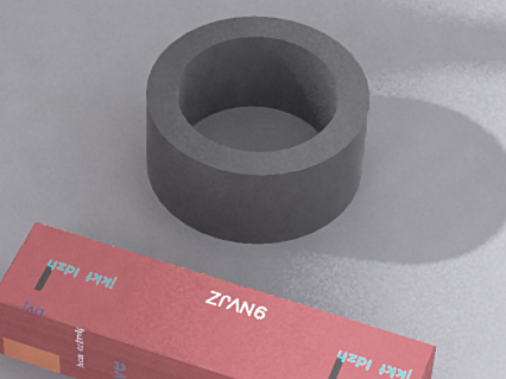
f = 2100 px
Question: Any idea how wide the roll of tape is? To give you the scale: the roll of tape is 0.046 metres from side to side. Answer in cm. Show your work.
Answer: Actual size = 4.6 cm (given)
So the width is 4.6 cm.
